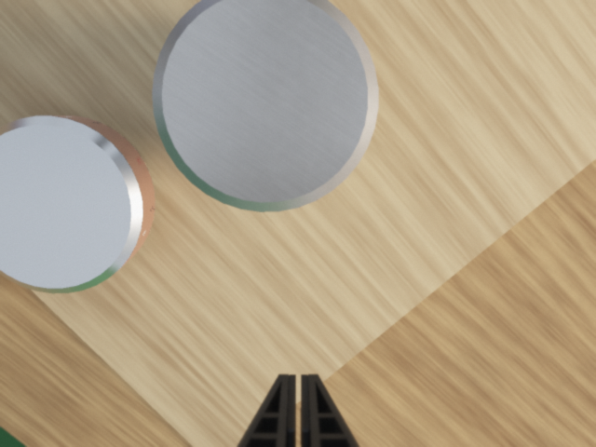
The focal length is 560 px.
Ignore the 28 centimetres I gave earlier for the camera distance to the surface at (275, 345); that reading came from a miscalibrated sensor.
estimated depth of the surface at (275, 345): 31.3 centimetres
